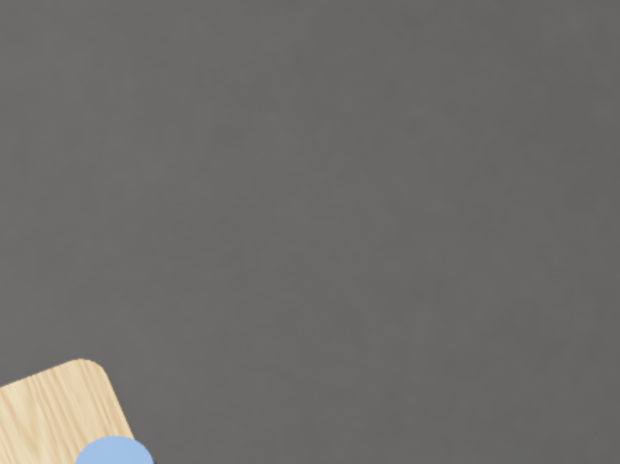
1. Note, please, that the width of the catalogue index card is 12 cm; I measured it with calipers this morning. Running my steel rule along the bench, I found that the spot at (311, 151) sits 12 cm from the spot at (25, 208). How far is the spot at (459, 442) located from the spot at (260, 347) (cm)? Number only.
9
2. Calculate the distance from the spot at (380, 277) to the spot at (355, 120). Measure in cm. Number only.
7
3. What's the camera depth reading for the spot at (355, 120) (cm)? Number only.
131
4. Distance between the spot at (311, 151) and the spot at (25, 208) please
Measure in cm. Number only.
12
